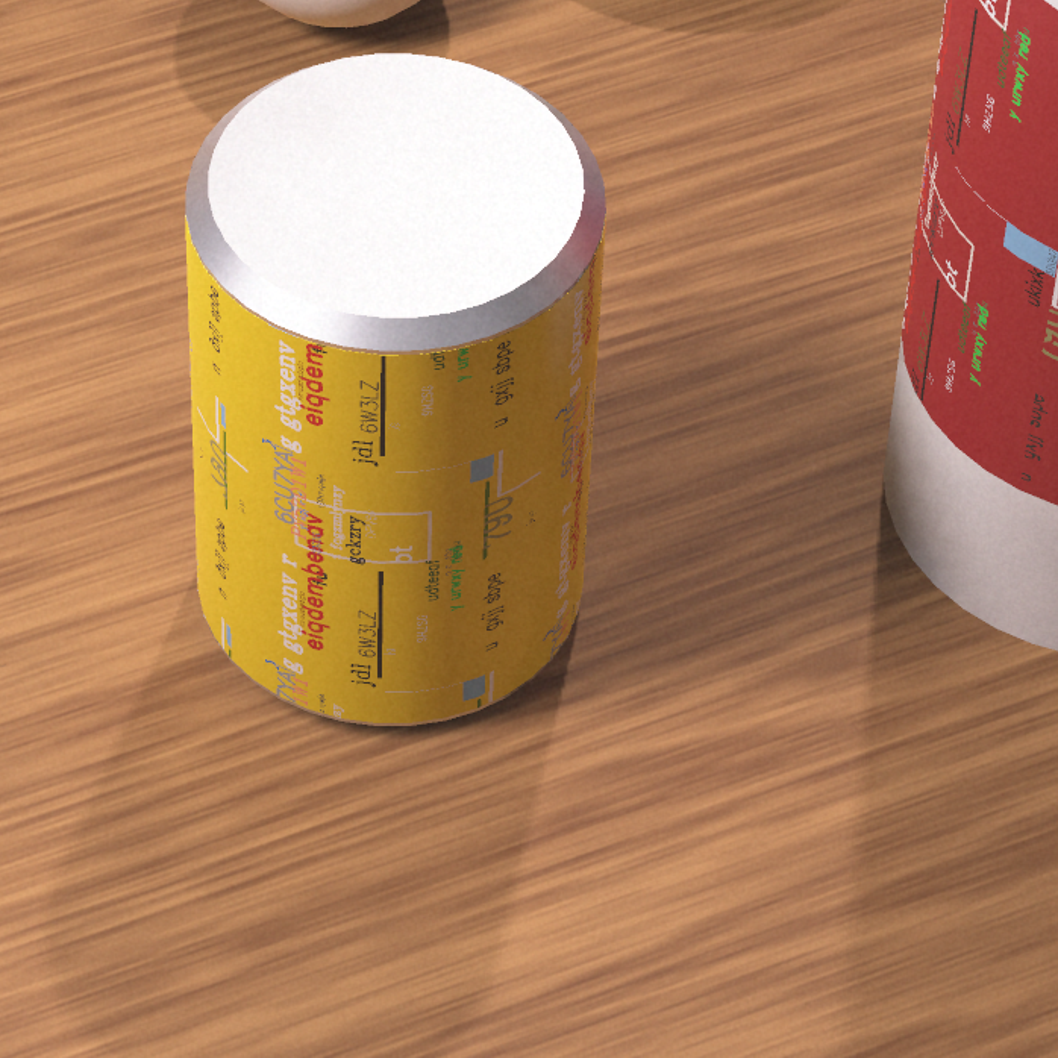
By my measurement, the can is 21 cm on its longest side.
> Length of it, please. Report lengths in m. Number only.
0.21
